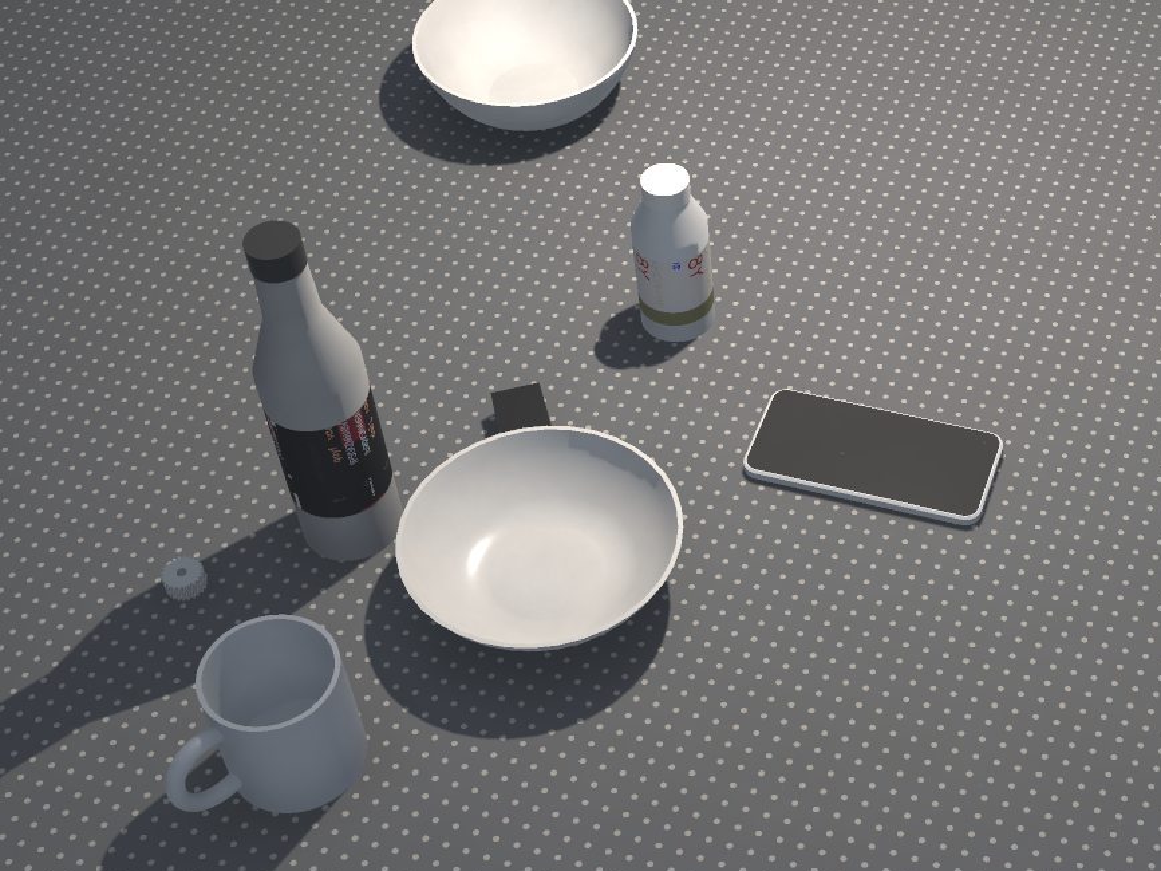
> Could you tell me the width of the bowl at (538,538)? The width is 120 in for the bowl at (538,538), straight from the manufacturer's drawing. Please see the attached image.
That 120 in doesn't fit this picture. I'd estimate 6.4 in.
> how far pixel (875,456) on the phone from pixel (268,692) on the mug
approximately 15.1 in
